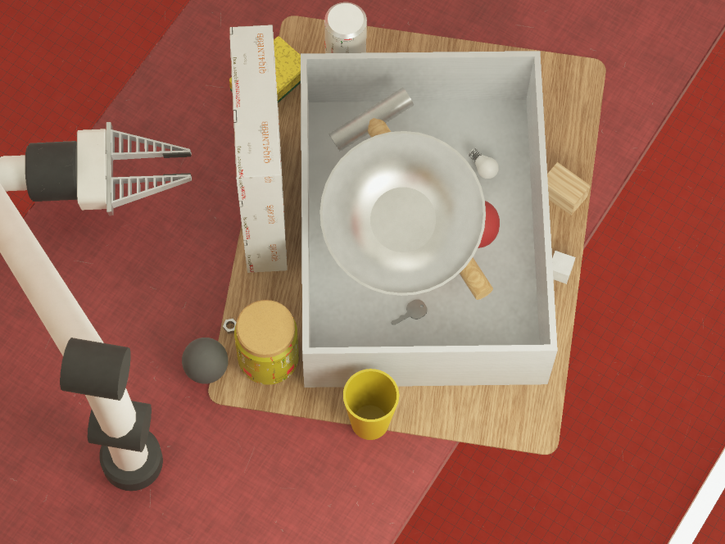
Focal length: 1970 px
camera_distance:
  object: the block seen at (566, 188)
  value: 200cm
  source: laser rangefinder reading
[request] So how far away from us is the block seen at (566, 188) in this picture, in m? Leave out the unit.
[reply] 2
